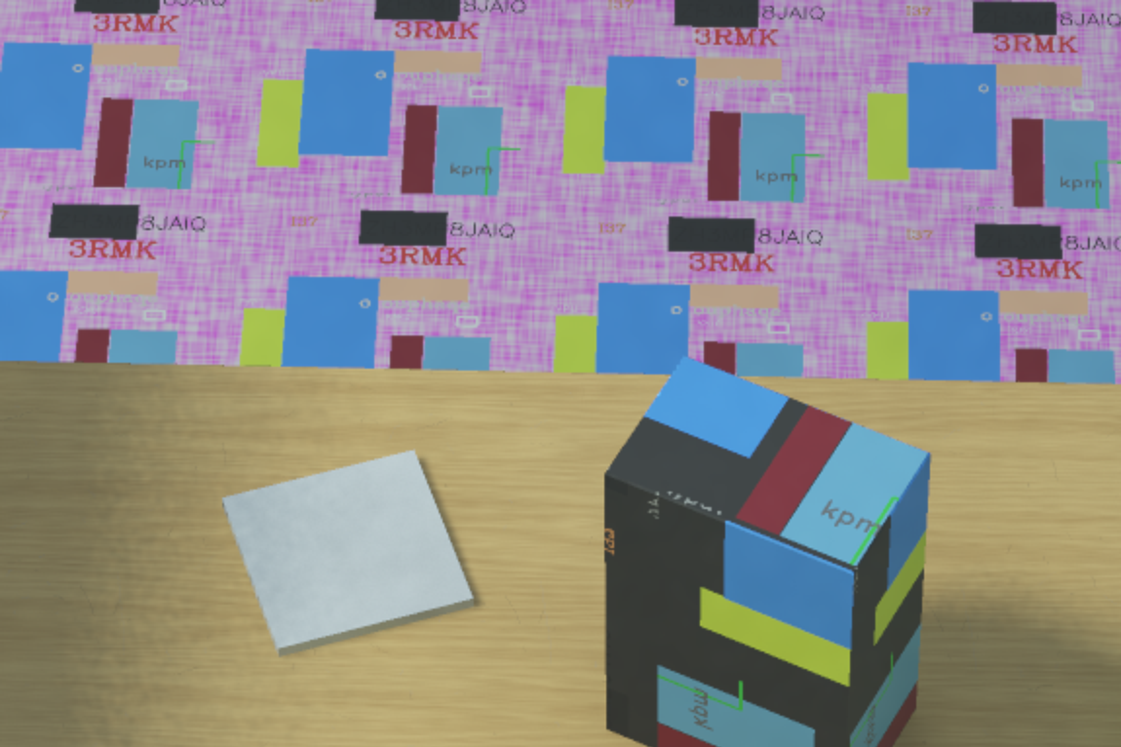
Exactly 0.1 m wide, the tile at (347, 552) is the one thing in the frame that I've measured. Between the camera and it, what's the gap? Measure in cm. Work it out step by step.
Actual size = 10.0 cm (from the question)
Opposite edges: (249, 577), (444, 527)
Apparent size = √((444 - 249)² + (577 - 527)²) = 201 px
Focal length ≈ 6090 px
Depth = focal length × actual size / apparent size = 6090 × 10.0 / 201 = 303.0 cm
